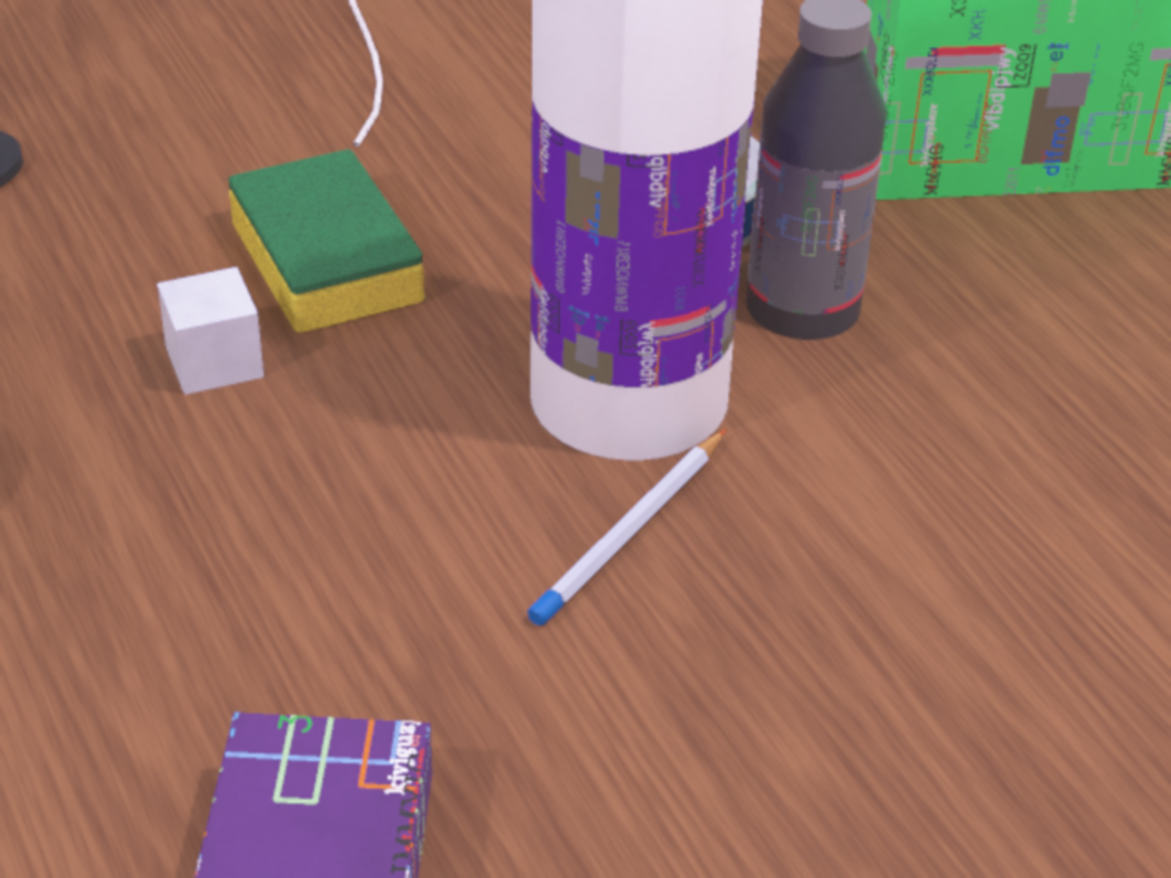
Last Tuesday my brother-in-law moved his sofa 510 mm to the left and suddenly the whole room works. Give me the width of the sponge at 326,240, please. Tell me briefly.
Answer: 72 mm, roughly.
